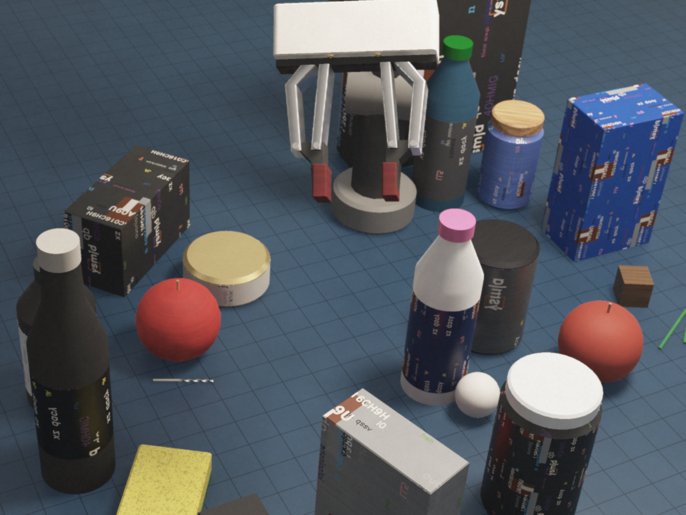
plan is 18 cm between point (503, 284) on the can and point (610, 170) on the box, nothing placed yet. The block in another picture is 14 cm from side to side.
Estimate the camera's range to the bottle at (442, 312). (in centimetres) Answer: 102.2 centimetres
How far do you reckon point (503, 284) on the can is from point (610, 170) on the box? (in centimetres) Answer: 20.5 centimetres
